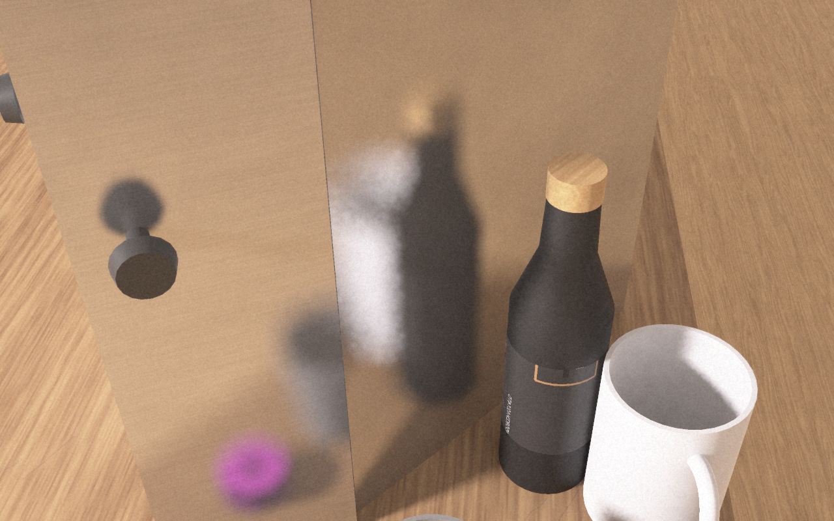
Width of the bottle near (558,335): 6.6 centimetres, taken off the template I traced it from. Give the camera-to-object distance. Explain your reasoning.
Real span = 6.6 cm (your figure)
Edge pixels: (508, 314), (611, 331)
Span in pixels = sqrt((611 - 508)^2 + (331 - 314)^2) = 104 px
Focal length: about 930 px
Distance from the camera = focal length * real span / span in pixels = 930 * 6.6 / 104 = 59.0 cm
